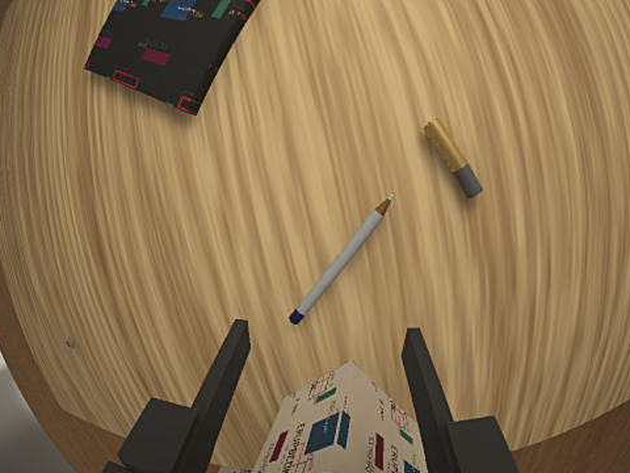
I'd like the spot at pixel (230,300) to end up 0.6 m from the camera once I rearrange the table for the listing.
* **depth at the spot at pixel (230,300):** 0.18 m
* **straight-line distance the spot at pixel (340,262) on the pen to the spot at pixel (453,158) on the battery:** 0.08 m
